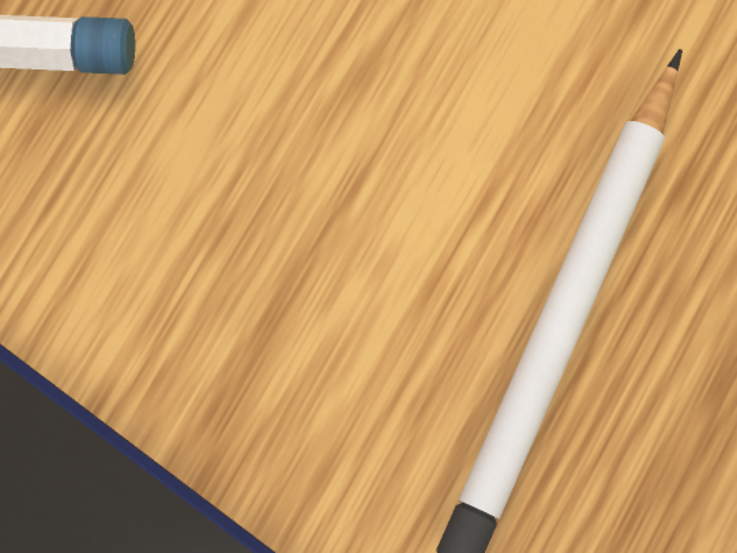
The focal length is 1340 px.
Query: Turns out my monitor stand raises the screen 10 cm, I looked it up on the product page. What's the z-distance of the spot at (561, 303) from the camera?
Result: ~25.1 cm.
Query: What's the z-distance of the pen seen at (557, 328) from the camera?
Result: ~25 cm.
